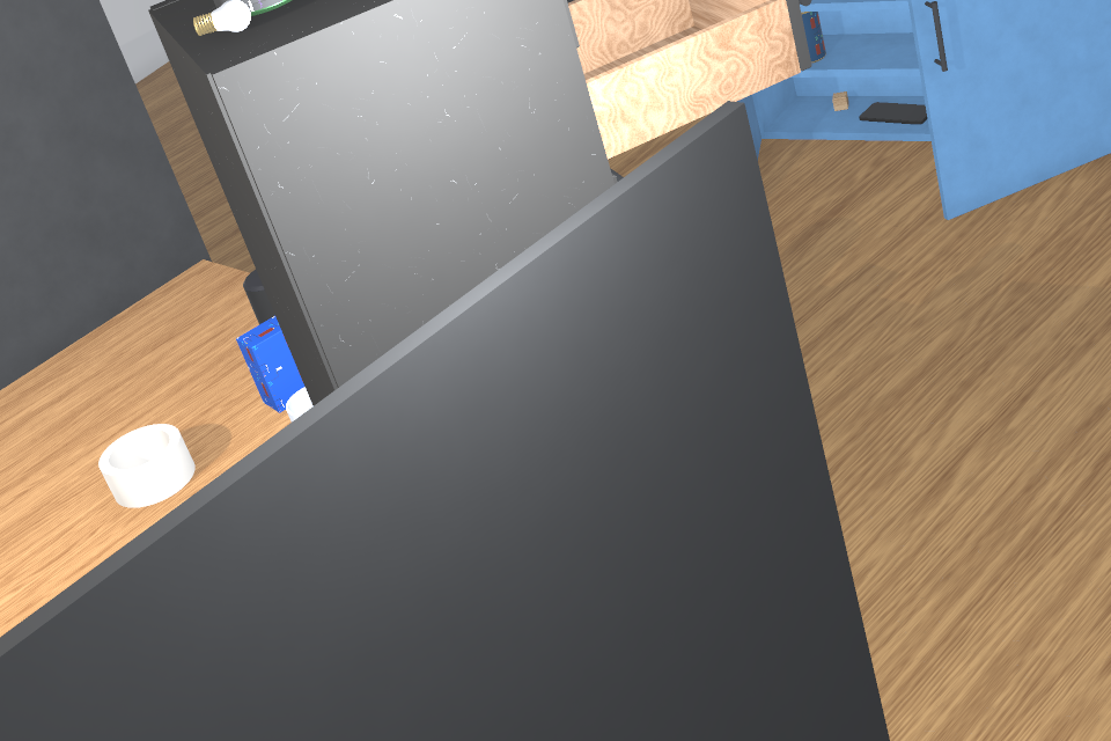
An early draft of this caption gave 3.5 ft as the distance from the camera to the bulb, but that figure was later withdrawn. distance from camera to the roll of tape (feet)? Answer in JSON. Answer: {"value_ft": 6.4}
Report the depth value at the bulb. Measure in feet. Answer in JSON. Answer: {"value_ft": 4.7}
